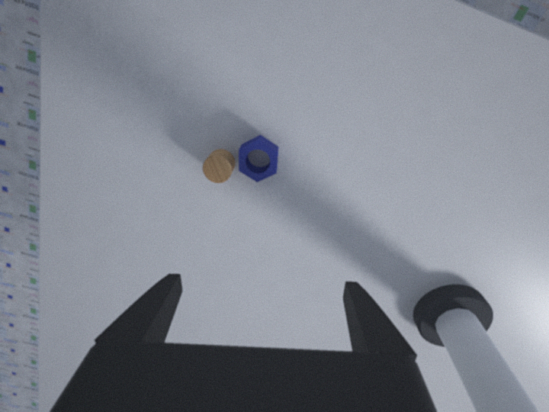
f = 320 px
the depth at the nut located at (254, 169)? Estimated at 32.7 cm.
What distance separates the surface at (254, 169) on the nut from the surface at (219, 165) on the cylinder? I'd say 3.6 cm.
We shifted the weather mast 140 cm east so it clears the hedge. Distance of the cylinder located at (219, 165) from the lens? Estimated at 31.3 cm.
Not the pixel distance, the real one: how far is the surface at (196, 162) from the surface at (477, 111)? I'd say 28.3 cm.
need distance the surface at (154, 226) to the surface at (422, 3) It comes to 35 cm.
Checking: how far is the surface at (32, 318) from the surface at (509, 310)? About 208.6 cm.
